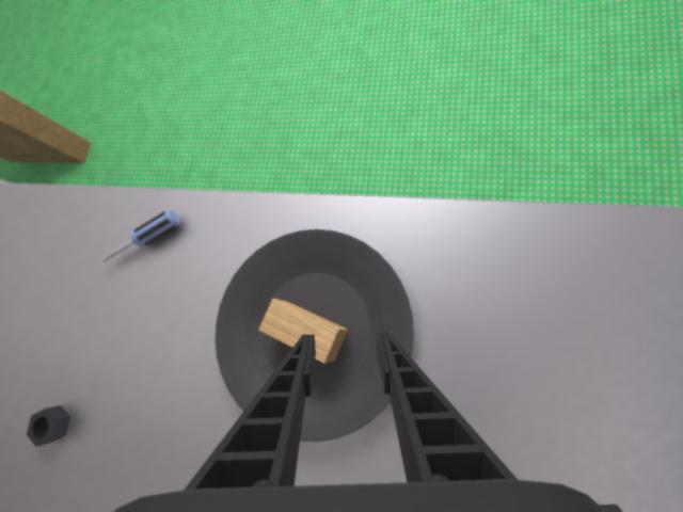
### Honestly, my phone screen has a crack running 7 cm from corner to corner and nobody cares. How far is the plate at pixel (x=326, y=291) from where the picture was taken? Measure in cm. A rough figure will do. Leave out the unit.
40

